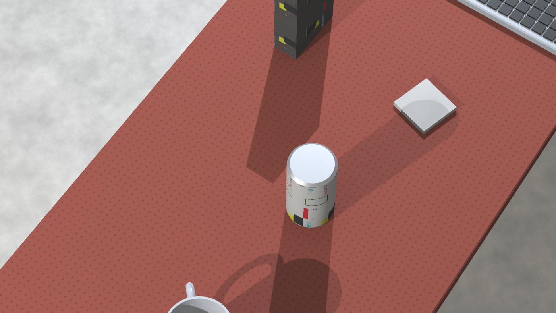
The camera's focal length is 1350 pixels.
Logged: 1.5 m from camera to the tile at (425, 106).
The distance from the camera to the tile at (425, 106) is 1.5 m.
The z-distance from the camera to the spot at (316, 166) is 1.4 m.
